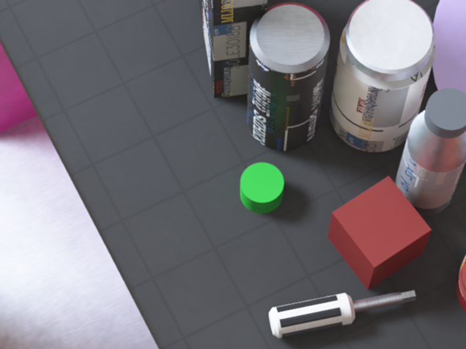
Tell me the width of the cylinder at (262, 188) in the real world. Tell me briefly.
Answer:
3cm
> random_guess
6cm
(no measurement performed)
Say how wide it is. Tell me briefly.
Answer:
Just about 3cm.
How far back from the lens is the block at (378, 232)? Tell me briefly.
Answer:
Close to 99.8cm.
